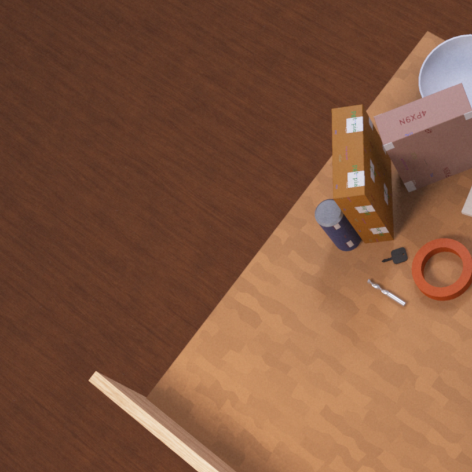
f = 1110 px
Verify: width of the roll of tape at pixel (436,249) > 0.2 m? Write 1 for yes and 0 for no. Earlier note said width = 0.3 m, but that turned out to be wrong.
0

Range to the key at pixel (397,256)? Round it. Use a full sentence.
The key at pixel (397,256) is at a depth of 2 m.

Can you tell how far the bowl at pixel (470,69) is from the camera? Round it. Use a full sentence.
The bowl at pixel (470,69) has a depth from the camera of 2.1 m.

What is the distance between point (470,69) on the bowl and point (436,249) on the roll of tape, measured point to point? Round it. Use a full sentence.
The 3D distance between point (470,69) on the bowl and point (436,249) on the roll of tape comes to 0.4 m.

